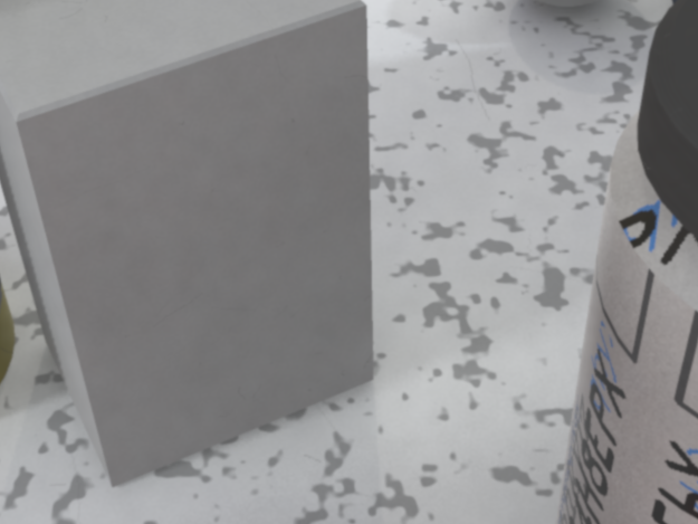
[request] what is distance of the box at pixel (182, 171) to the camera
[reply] approx. 21.6 centimeters
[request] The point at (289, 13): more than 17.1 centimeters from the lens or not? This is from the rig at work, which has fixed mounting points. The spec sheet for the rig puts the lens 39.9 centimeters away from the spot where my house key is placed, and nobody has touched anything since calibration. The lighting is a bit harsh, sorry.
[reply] yes
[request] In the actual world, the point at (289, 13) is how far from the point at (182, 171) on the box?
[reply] approx. 3.3 centimeters
